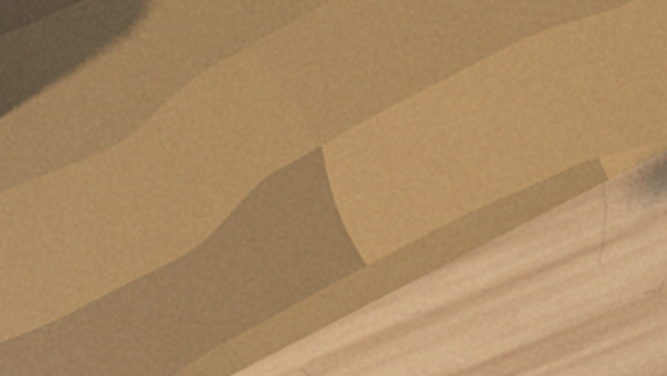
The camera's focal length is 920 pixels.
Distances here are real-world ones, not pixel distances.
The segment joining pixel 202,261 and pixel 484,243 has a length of 4.9 centimeters.
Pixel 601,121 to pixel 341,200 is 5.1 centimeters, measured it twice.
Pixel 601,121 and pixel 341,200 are 5.1 centimeters apart.
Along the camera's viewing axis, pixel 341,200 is 17.5 centimeters out.
